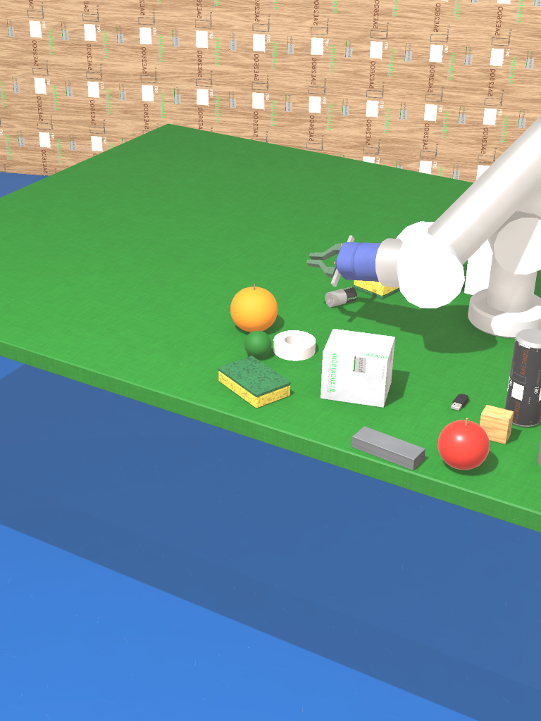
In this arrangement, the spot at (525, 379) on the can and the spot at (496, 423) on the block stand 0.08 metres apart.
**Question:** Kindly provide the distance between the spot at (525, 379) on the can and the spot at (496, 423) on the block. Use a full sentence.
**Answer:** Measured point to point, the spot at (525, 379) on the can and the spot at (496, 423) on the block are 0.08 metres apart.

